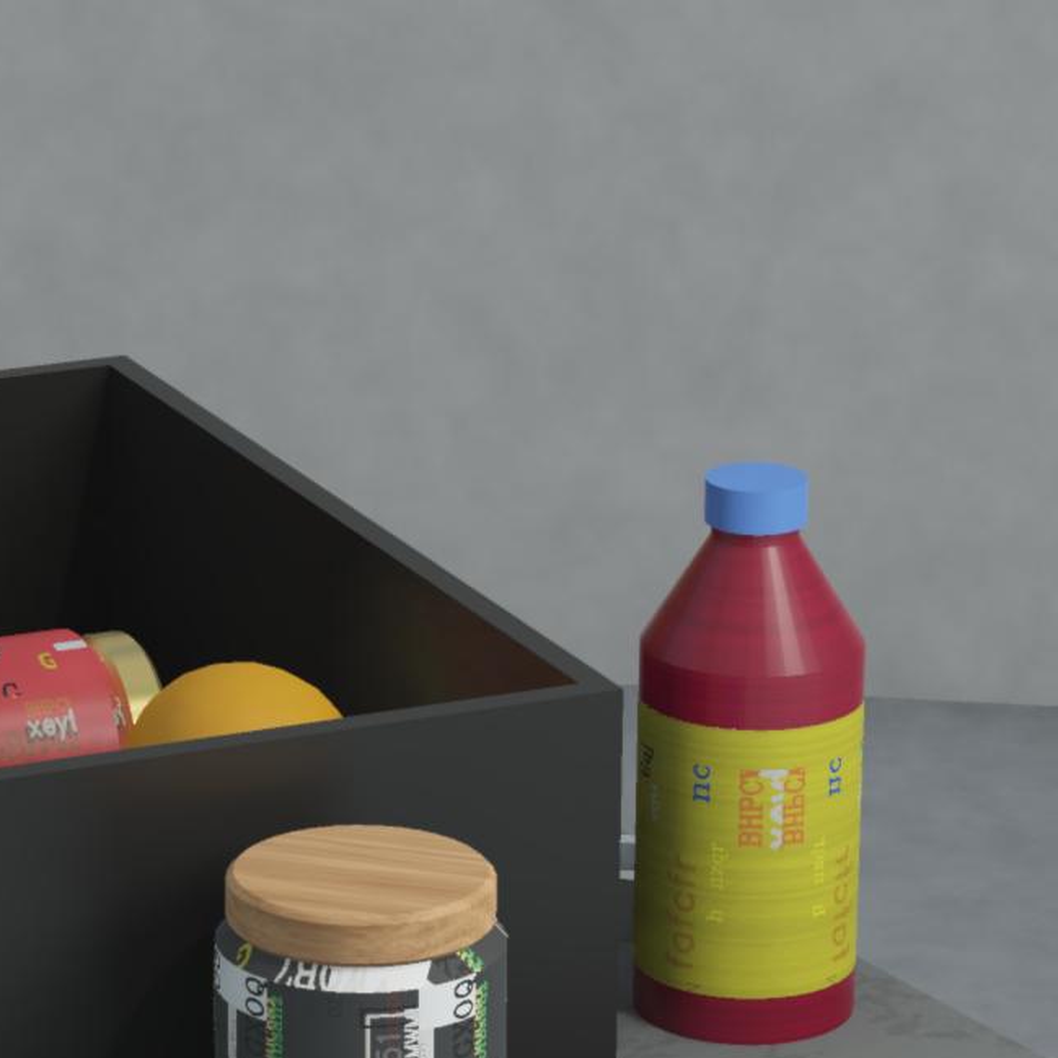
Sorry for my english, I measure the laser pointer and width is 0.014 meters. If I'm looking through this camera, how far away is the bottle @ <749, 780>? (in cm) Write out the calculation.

Physical size ≈ 6.5 cm
Opposite edges: (638, 750), (861, 756)
Size in the image = √((861 − 638)² + (756 − 750)²) = 223 px
Focal length ≈ 6090 px
Distance = focal length × physical size / size in the image = 6090 × 6.5 / 223 = 177.5 cm
